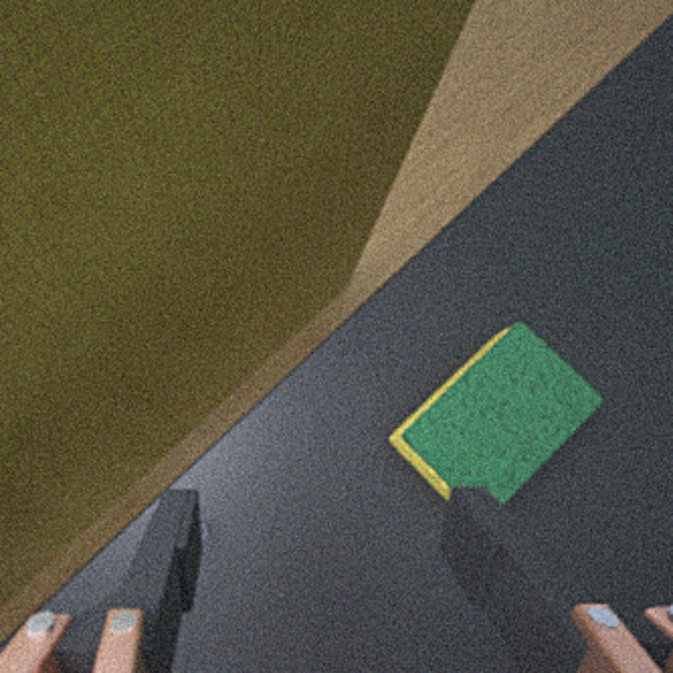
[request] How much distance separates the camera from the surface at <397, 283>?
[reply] around 28.8 centimetres
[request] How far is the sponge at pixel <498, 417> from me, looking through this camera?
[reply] around 24.1 centimetres
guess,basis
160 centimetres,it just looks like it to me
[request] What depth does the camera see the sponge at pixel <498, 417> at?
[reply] around 24.1 centimetres
